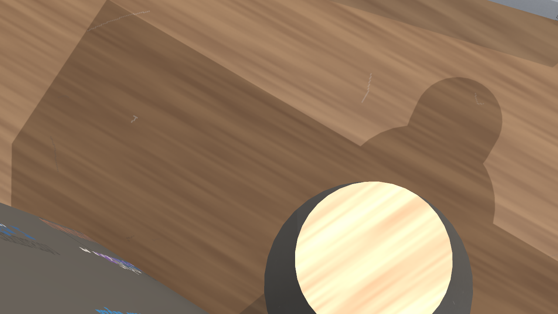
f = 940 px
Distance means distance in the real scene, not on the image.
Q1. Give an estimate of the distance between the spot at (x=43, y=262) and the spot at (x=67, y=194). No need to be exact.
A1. About 8 inches.

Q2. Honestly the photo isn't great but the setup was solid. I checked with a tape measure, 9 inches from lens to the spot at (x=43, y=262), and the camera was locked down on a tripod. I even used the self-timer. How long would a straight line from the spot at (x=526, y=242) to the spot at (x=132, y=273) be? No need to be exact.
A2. It comes to 6 inches.

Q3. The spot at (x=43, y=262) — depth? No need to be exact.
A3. It's 9 inches, as stated.

